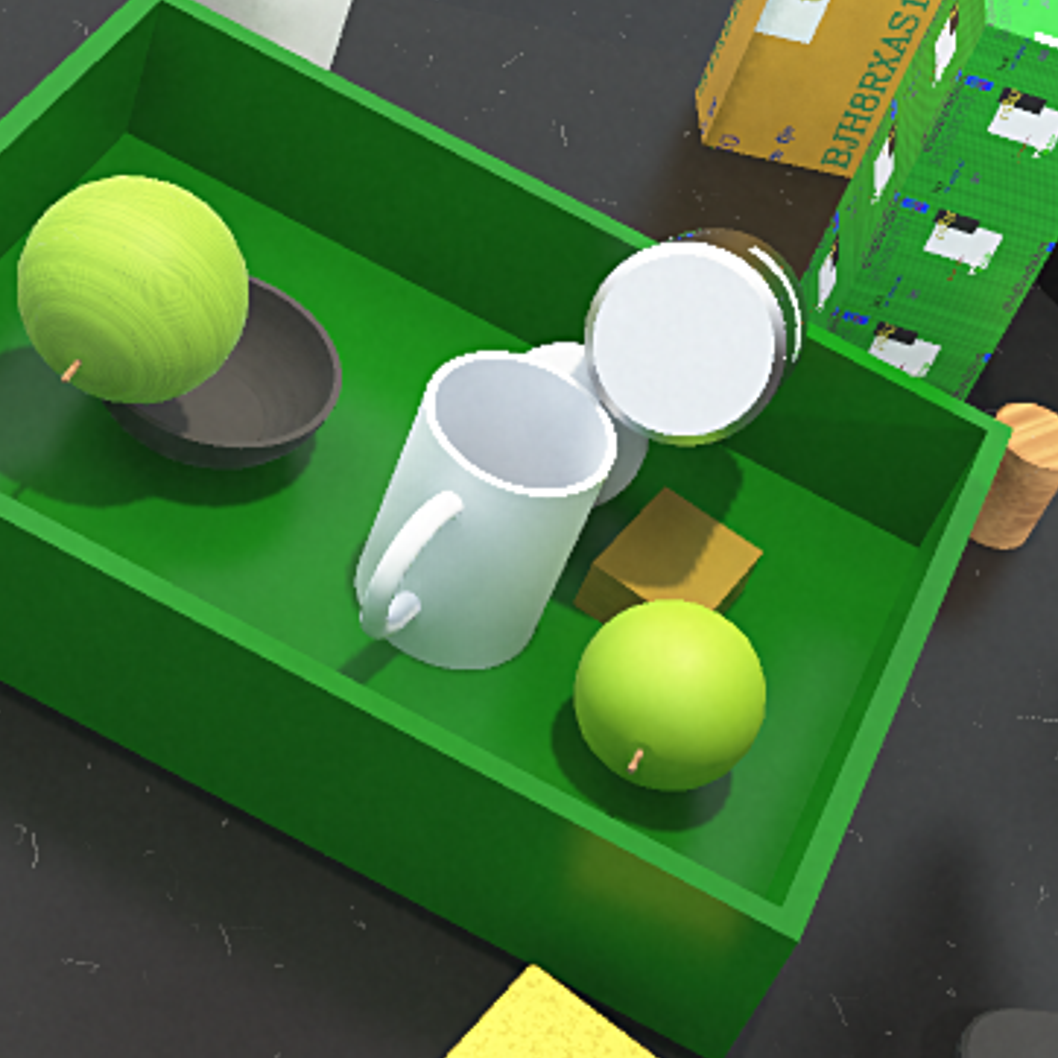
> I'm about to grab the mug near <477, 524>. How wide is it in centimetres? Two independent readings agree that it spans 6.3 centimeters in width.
6.3 cm.
